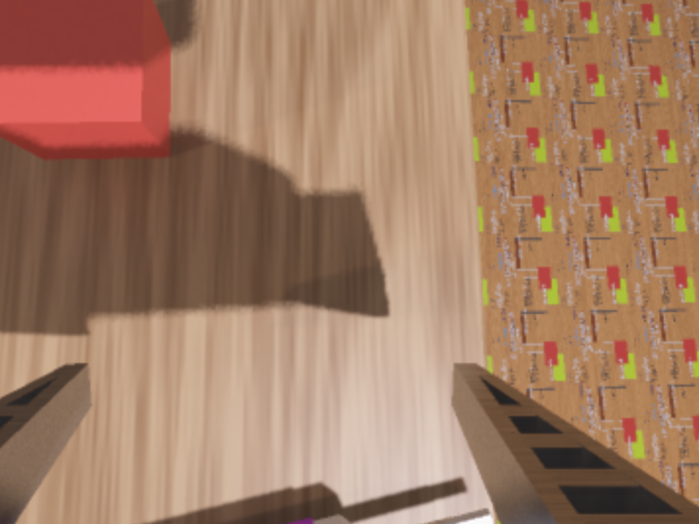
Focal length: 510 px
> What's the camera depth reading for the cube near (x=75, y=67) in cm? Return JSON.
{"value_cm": 10.7}
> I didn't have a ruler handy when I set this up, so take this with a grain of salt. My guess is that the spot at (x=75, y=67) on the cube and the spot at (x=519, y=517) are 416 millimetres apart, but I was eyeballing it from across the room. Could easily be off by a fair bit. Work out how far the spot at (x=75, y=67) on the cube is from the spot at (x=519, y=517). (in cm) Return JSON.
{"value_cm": 12.1}
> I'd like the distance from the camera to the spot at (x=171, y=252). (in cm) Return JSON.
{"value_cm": 14.5}
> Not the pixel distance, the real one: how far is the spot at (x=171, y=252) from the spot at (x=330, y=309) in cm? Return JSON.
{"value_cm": 4.9}
